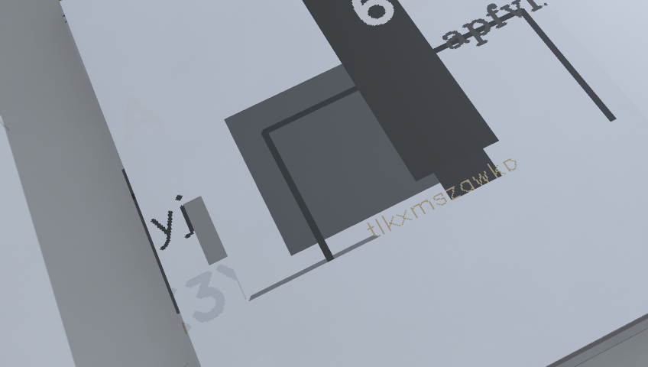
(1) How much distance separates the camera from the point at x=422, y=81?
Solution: 219 mm
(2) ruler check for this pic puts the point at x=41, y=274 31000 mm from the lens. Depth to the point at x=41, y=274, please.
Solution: It looks closer to 227 mm, so I'd double-check that 31000 mm.
